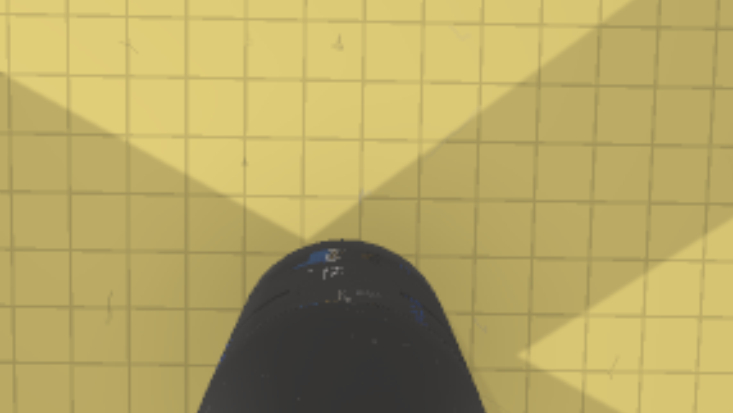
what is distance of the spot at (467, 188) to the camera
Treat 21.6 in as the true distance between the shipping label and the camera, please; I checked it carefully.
about 10.2 in

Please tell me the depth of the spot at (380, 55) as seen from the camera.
about 10 in

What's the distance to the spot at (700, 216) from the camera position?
about 10.3 in

